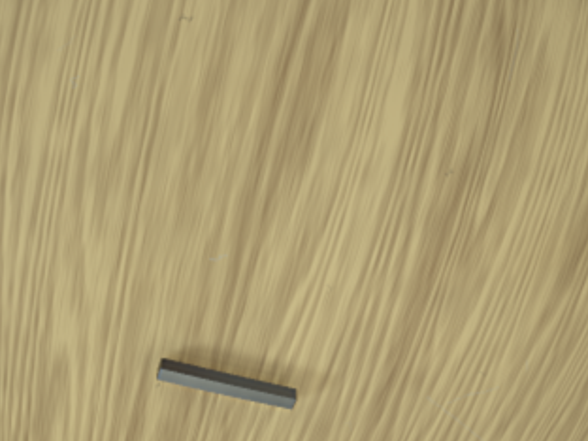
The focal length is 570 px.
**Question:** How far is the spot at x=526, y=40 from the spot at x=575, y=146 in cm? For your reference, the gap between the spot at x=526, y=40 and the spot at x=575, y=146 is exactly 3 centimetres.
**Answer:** 3 centimetres

